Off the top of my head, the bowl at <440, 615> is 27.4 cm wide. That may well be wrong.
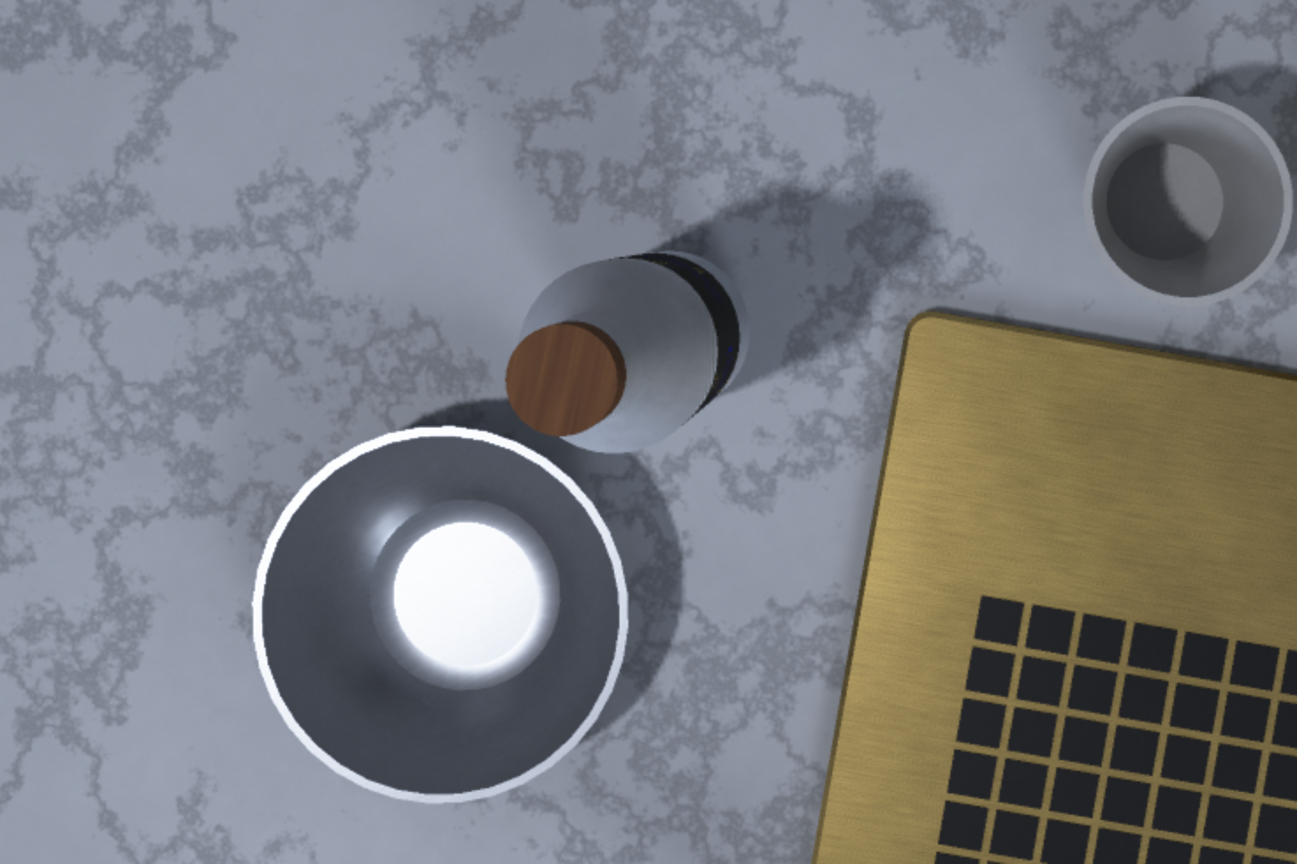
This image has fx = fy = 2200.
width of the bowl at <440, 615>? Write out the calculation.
Distance ~ 78.2 cm
Edge pixels: (254, 615), (627, 615)
Size in pixels = 627 - 254 = 373 px
True size = distance * size in pixels / focal length = 78.2 * 373 / 2200 = 13.3 cm
